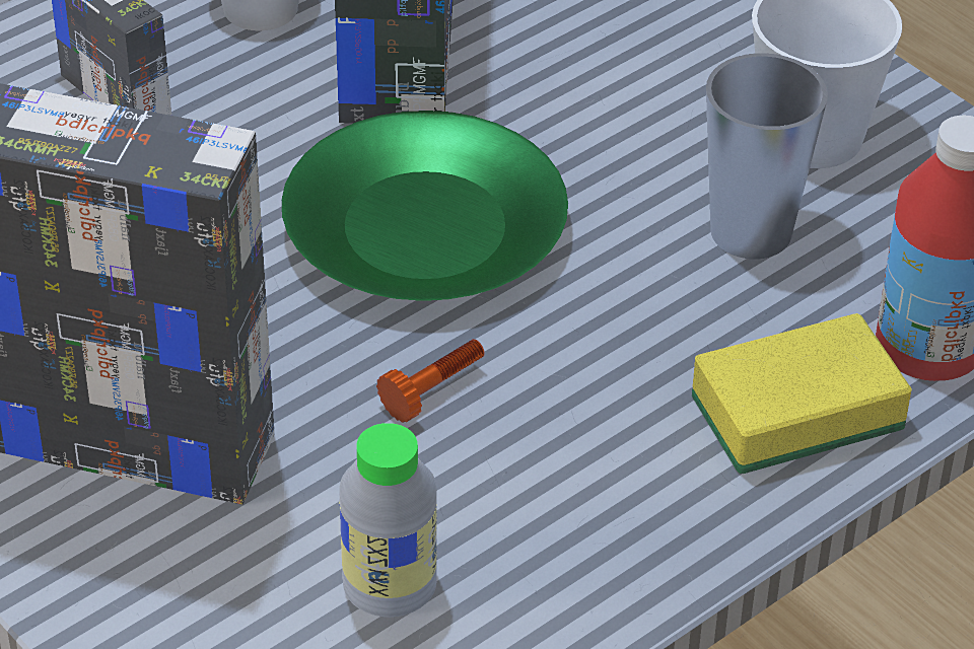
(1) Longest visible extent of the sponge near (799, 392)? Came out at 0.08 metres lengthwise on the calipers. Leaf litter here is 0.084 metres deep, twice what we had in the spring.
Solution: 0.08 metres
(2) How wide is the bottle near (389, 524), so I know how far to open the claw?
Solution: 0.04 metres
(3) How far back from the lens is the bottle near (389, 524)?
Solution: 0.97 metres
